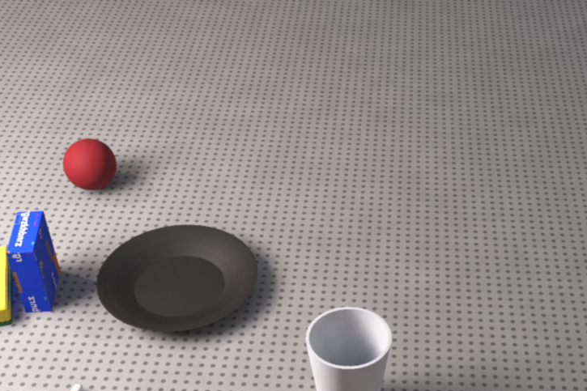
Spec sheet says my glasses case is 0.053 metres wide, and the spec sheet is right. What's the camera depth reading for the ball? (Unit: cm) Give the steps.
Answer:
True size ~ 6.4 cm
Edge pixels: (63, 164), (116, 164)
Apparent size = 116 - 63 = 53 px
Focal length ~ 940 px
Depth = focal length * true size / apparent size = 940 * 6.4 / 53 = 113.5 cm
